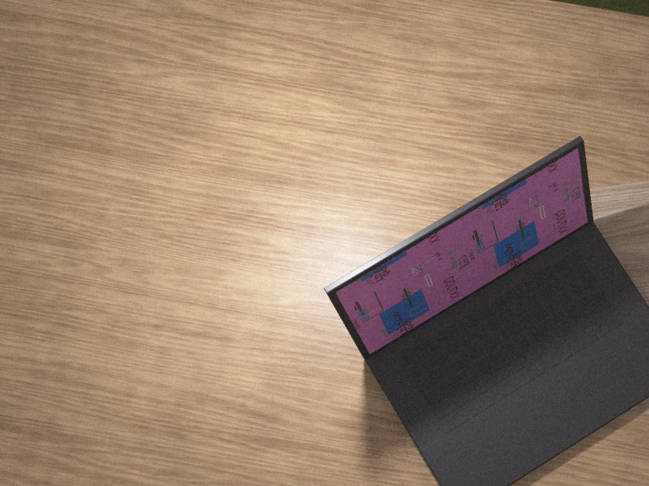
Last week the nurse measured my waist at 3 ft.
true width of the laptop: 1.1 ft
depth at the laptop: 5.6 ft
